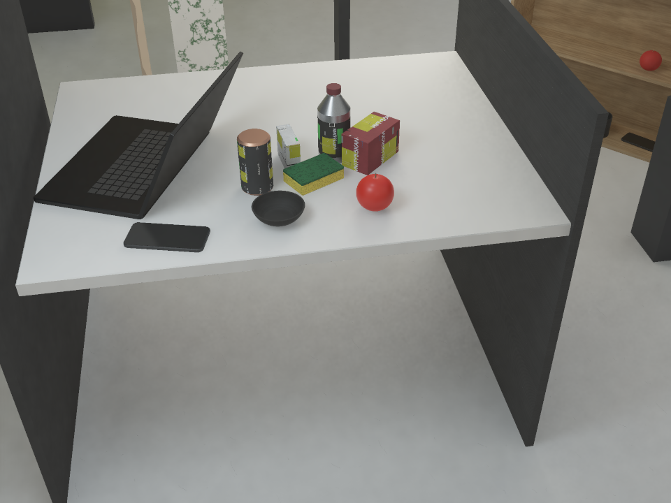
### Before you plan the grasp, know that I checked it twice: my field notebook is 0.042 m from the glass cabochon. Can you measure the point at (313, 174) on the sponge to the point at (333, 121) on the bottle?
Around 0.12 m.

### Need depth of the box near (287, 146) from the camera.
Around 1.66 m.

